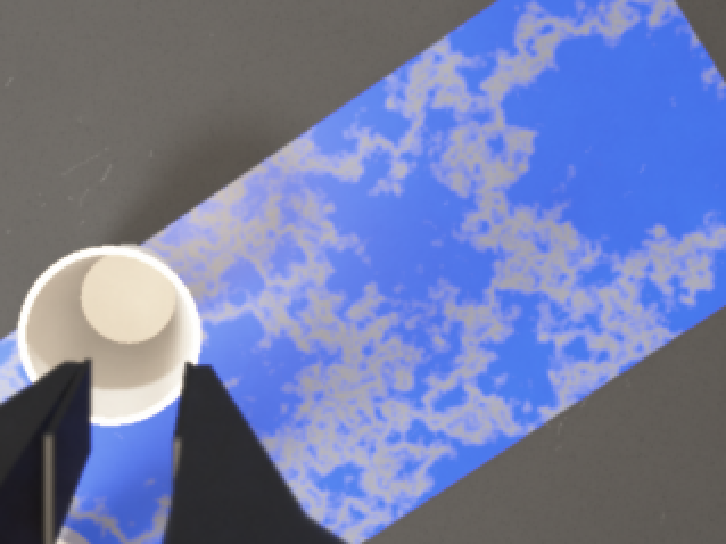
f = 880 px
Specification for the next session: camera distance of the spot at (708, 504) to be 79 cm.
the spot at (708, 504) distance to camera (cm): 59.4
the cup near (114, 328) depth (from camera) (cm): 50.6
